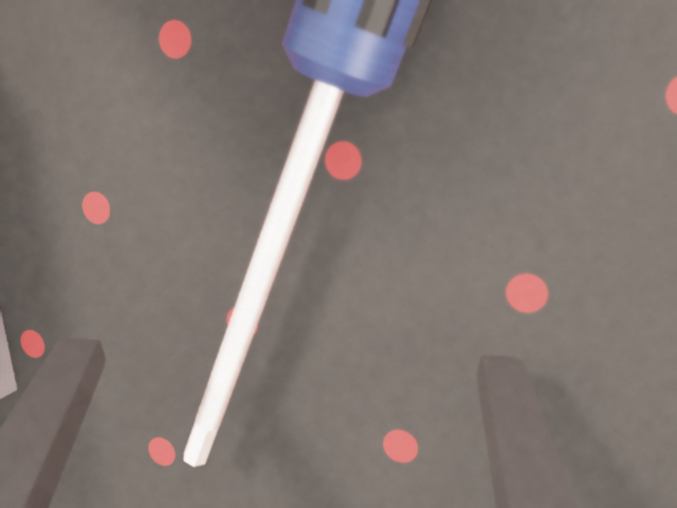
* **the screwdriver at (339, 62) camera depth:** 10.3 centimeters
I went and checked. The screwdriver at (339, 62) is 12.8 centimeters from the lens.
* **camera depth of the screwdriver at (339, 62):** 12.8 centimeters
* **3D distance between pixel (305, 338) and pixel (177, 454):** 5.9 centimeters
